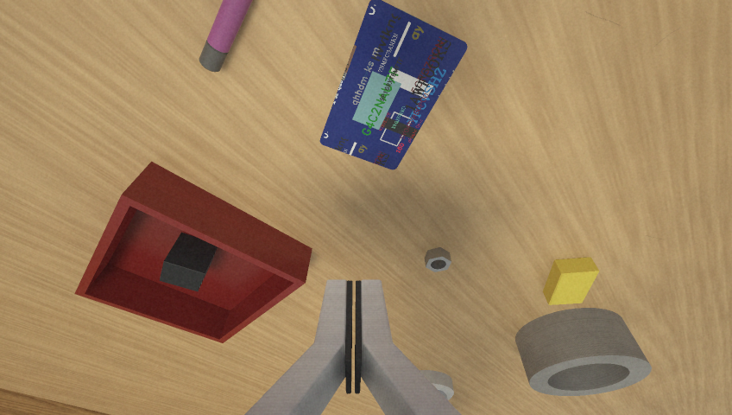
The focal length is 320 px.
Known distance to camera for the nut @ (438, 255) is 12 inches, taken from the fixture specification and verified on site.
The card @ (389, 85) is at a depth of 8 inches.
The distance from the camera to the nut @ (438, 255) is 12 inches.
